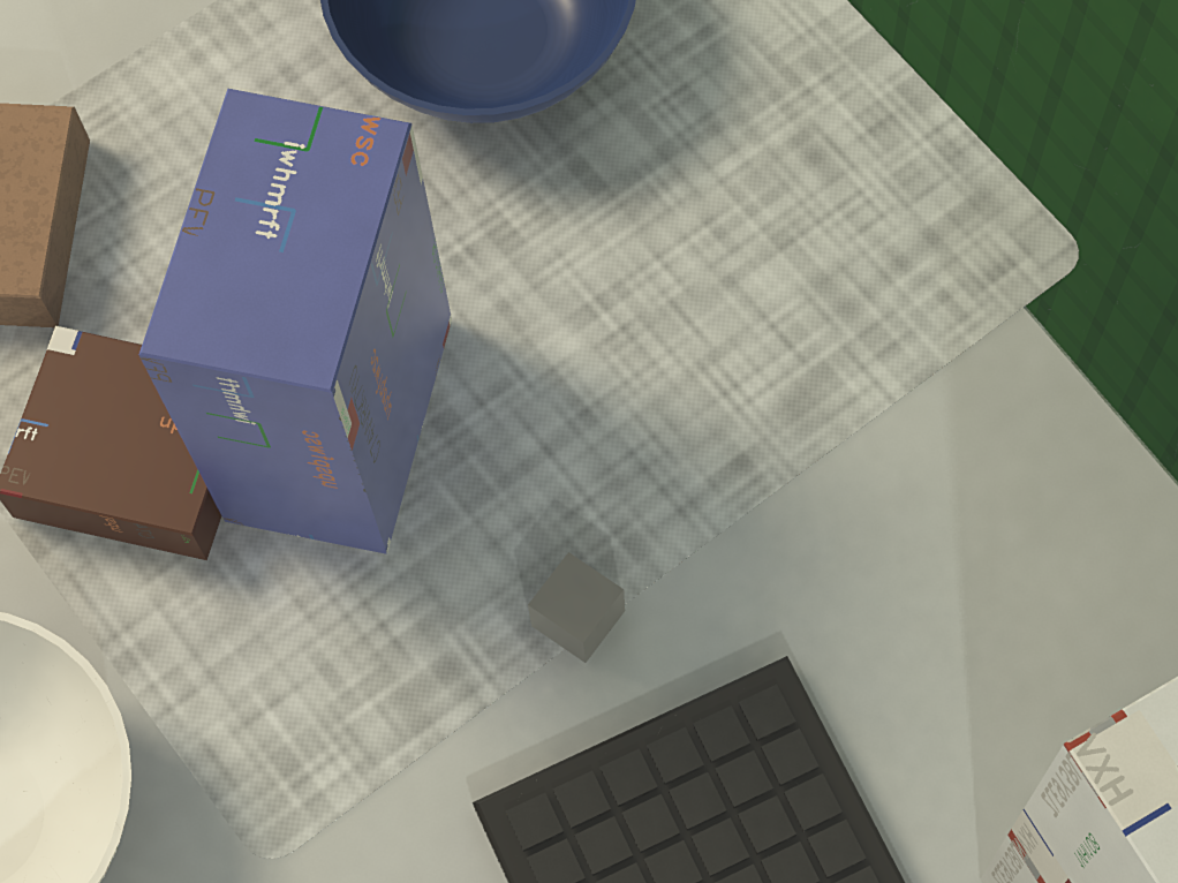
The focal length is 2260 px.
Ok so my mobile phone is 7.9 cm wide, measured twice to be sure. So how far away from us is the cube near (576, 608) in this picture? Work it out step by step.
Real size: about 3.1 cm
Edge pixels: (543, 584), (610, 630)
Size in the image = sqrt((610 - 543)^2 + (630 - 584)^2) = 81 px
Distance from the camera = focal length * real size / size in the image = 2260 * 3.1 / 81 = 86.5 cm
